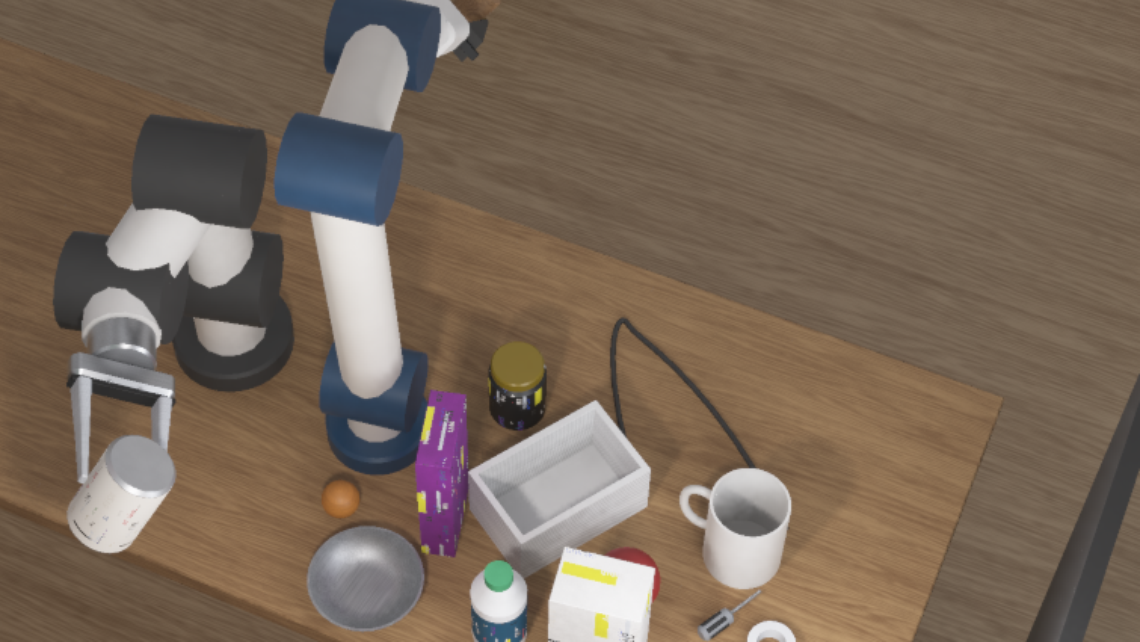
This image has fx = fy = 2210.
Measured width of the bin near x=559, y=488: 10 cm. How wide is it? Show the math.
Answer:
Real size = 10.0 cm (given)
So the width is 10.0 cm.
